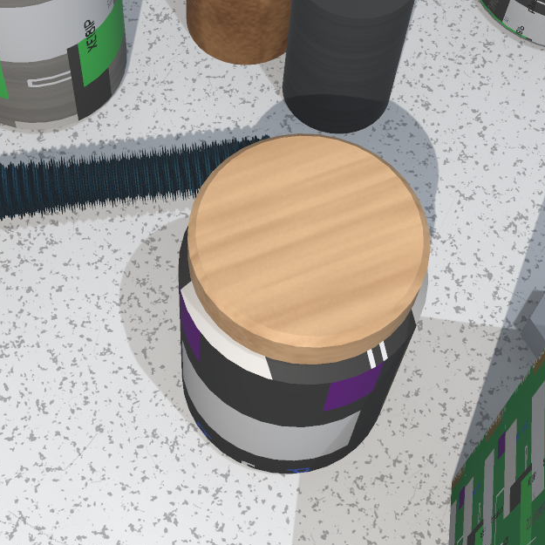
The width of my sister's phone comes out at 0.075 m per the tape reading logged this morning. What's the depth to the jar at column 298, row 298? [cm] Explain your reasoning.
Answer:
Real size ≈ 6.3 cm
Endpoints: (178, 295), (421, 312)
Size in pixels = √((421 - 178)² + (312 - 295)²) = 244 px
Focal length ≈ 1150 px
Distance from the camera = focal length · real size / size in pixels = 1150 · 6.3 / 244 = 29.7 cm
